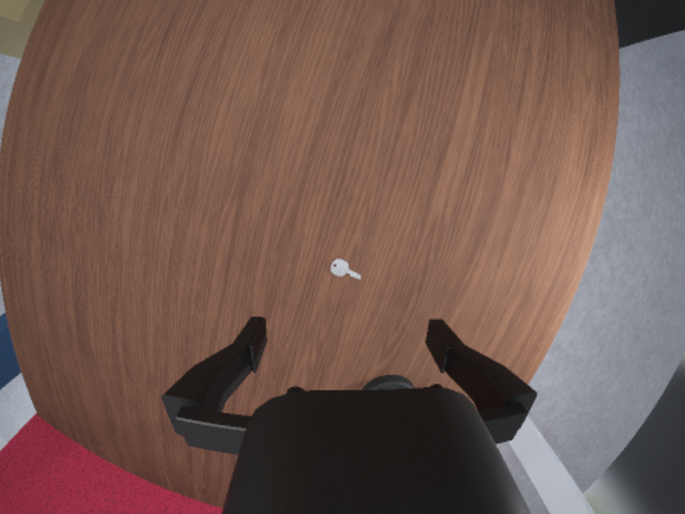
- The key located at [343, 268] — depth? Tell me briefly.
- It's 36.2 cm away.
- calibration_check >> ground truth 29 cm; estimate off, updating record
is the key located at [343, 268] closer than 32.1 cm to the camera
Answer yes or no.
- yes
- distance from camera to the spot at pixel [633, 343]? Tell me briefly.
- 114.1 cm from the camera.
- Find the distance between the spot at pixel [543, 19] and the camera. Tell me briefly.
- 22.5 cm.
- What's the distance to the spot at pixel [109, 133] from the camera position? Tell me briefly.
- The depth is 23.9 cm.
